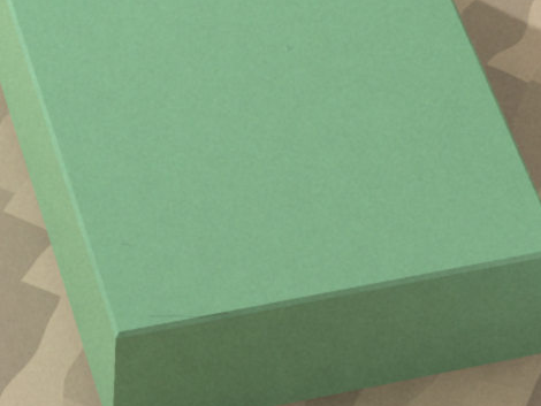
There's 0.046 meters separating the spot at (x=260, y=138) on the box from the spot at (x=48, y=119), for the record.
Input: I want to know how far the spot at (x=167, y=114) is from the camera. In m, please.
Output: roughly 0.729 meters
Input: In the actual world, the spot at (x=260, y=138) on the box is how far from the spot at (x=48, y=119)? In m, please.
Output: 0.046 meters
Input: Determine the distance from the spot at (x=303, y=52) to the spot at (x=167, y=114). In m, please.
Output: roughly 0.036 meters
